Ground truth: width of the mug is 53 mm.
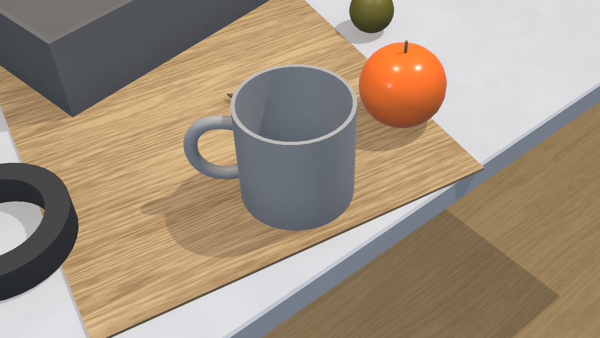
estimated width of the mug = 53 mm
